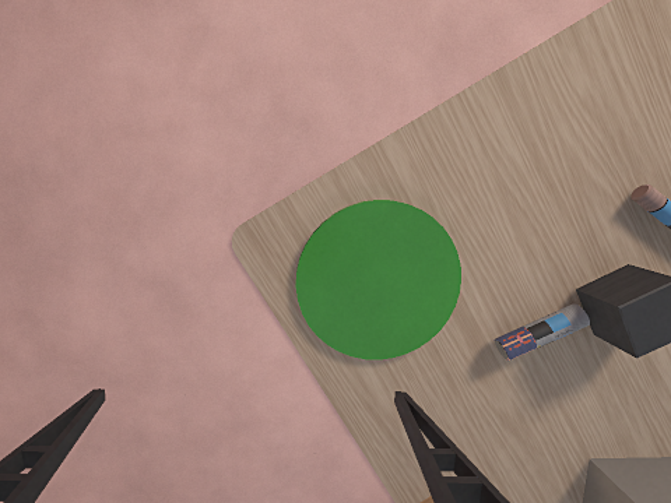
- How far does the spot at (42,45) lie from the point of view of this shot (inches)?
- 7.7 inches
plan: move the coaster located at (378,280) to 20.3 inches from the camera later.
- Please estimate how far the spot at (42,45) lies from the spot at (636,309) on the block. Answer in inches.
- 13.4 inches
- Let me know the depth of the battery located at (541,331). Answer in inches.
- 9.6 inches
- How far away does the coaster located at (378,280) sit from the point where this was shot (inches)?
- 9.3 inches
